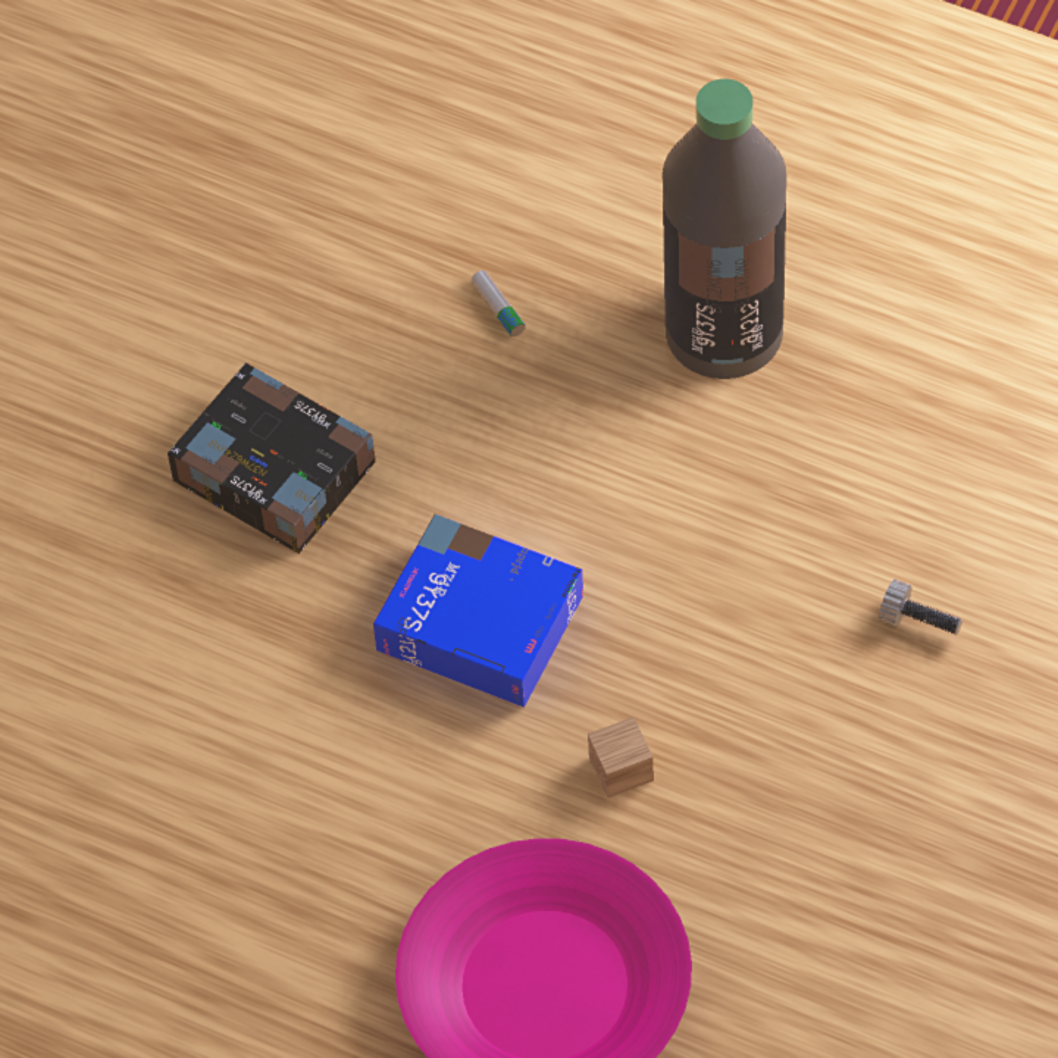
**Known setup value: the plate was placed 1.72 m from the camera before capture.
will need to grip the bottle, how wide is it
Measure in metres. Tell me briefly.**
0.05 m wide.

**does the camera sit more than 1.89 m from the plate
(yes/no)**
no

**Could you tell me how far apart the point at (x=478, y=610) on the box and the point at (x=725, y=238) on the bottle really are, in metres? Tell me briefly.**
0.19 m

